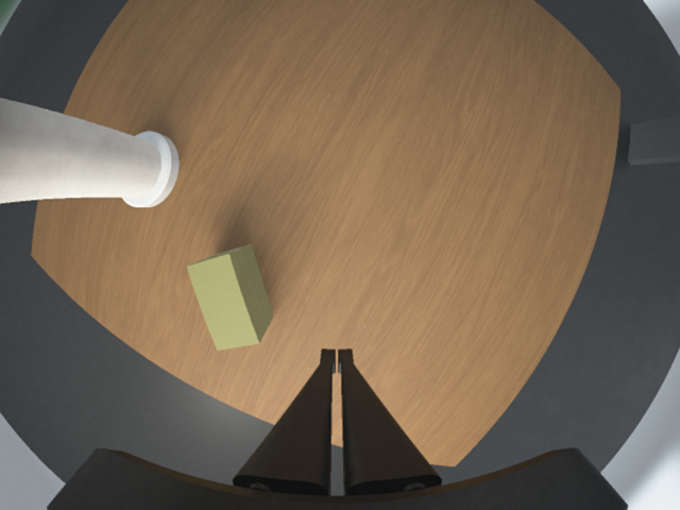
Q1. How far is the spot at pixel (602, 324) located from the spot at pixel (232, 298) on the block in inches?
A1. 72.9 inches

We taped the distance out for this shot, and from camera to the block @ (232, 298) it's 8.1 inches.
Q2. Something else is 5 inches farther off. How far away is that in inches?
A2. 13.1 inches

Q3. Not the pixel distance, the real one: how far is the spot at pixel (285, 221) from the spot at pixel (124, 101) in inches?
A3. 10.9 inches

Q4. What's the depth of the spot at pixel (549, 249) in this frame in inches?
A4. 10.9 inches

